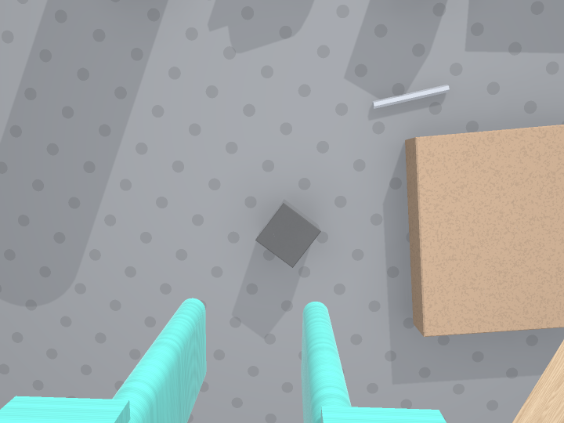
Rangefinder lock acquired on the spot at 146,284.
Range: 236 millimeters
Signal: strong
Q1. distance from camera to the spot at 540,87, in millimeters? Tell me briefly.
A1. 216 millimeters.

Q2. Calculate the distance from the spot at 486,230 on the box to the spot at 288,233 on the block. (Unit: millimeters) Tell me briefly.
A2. Straight line: 114 millimeters.

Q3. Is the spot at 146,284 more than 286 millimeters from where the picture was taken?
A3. no

